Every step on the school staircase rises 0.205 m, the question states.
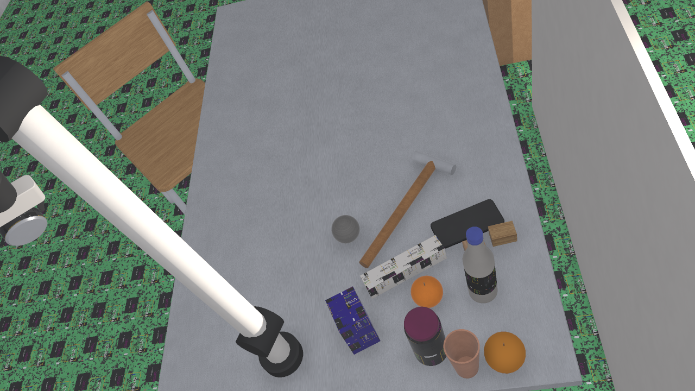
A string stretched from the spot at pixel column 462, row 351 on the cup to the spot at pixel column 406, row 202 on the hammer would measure 0.385 m.
